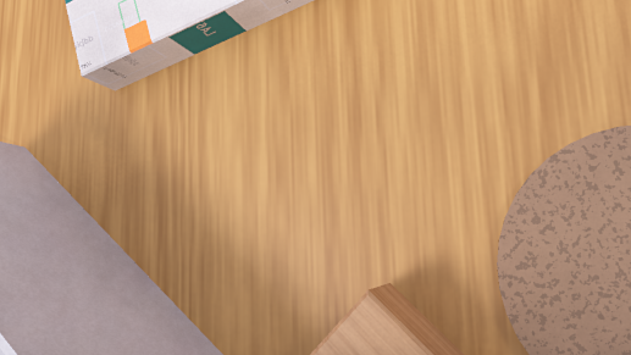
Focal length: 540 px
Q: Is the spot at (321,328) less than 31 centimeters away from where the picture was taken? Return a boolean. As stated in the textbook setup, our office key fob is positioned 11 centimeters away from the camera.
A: true
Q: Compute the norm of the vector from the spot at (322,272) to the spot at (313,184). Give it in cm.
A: 3.3 centimeters
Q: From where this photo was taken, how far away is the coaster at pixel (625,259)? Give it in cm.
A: 16.4 centimeters
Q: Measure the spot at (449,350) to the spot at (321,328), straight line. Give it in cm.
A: 4.9 centimeters
